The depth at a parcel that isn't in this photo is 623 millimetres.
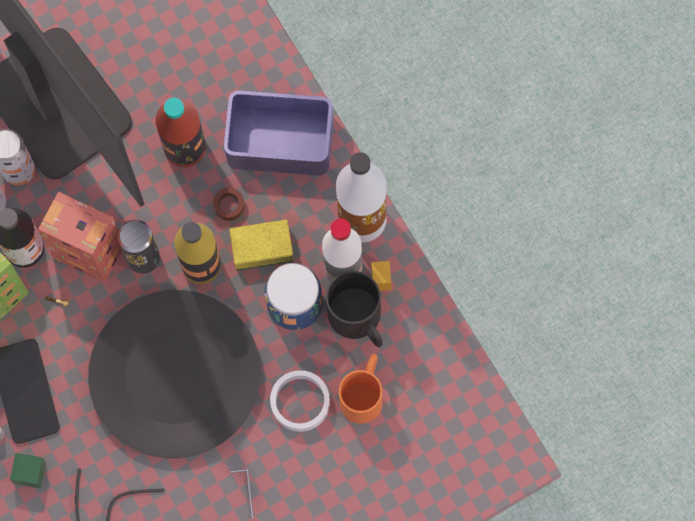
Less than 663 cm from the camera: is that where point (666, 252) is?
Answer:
Yes.
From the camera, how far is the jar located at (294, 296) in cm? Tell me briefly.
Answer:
It's about 353 cm away.
